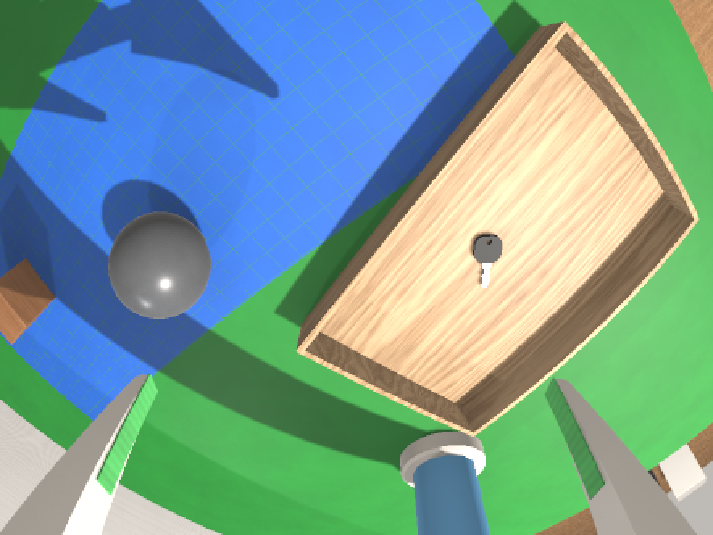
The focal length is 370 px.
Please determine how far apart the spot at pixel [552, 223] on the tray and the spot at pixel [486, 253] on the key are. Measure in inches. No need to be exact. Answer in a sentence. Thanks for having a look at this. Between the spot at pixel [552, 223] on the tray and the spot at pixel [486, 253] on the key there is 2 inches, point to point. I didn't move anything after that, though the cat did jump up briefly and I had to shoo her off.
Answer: Measured in 3D, the distance from the spot at pixel [552, 223] on the tray to the spot at pixel [486, 253] on the key is 2 inches.
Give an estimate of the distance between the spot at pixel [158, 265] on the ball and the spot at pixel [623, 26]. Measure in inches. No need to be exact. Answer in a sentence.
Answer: Going straight from the spot at pixel [158, 265] on the ball to the spot at pixel [623, 26] covers 12 inches.
